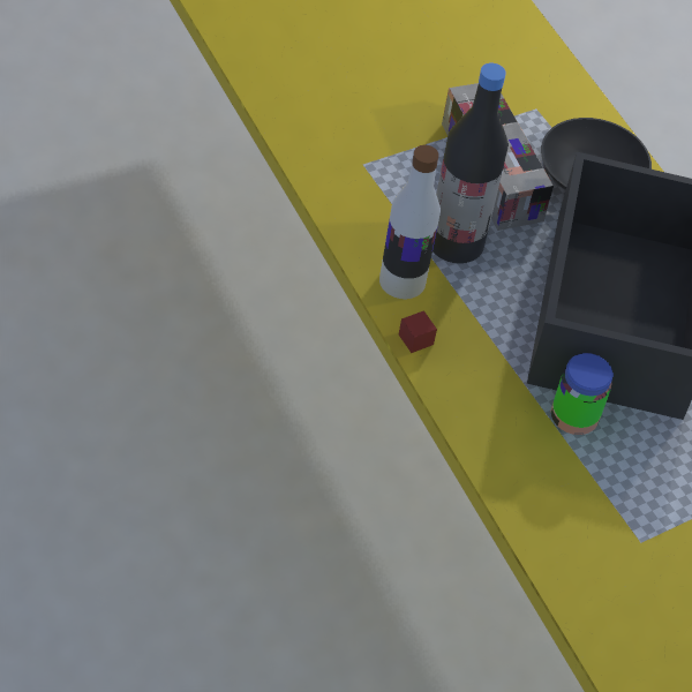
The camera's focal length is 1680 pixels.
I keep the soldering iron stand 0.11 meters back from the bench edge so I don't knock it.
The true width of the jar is 0.06 meters.
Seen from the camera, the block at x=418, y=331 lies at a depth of 2.07 meters.
